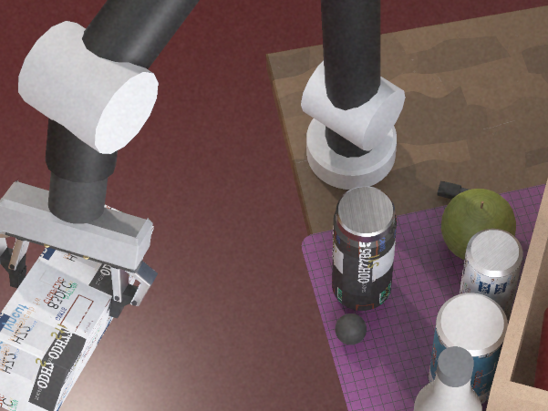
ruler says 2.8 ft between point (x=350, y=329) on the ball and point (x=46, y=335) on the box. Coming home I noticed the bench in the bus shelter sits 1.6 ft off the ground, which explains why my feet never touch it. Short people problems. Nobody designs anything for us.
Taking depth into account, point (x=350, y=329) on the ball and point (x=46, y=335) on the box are 2.8 ft apart.
